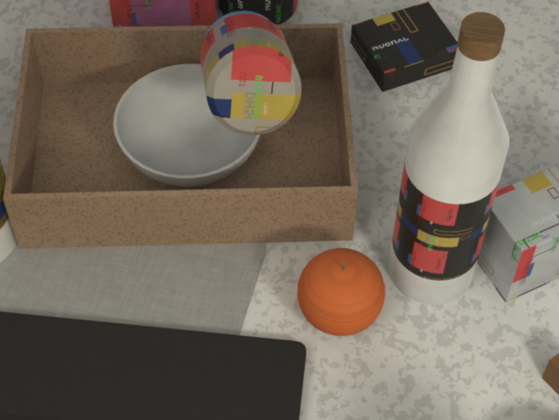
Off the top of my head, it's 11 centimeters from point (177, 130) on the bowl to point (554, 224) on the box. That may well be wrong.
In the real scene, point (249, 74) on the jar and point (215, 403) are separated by 27.1 centimeters, point to point.
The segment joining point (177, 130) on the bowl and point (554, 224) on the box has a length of 37.1 centimeters.
